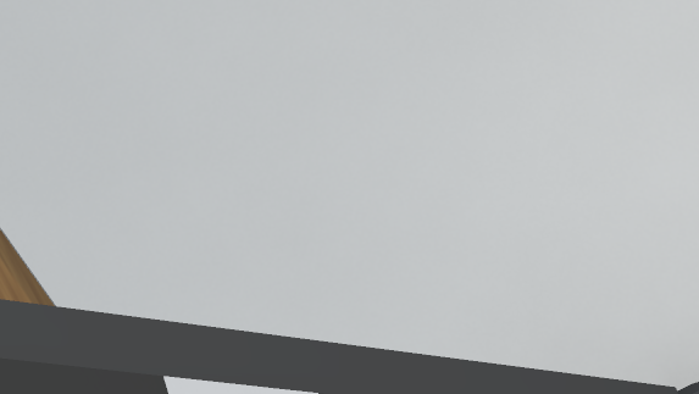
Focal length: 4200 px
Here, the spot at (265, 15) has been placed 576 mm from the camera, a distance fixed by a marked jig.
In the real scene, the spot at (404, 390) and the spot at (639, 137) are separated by 94 mm, point to point.
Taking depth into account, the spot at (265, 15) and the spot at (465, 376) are 90 mm apart.
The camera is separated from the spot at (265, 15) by 576 mm.
